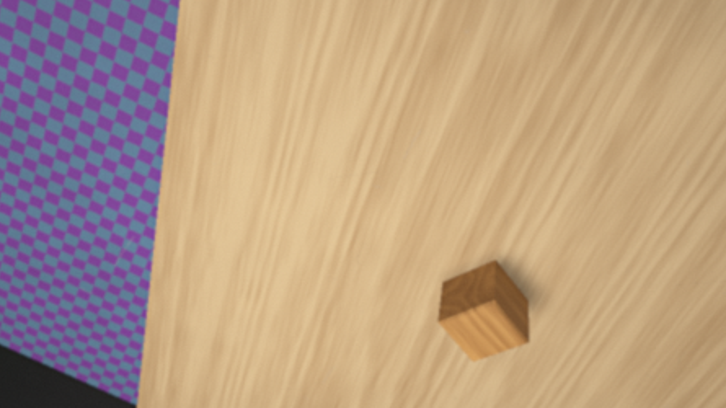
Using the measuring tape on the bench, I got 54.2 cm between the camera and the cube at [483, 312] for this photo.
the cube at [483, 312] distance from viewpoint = 54.2 cm
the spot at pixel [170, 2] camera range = 48.9 cm
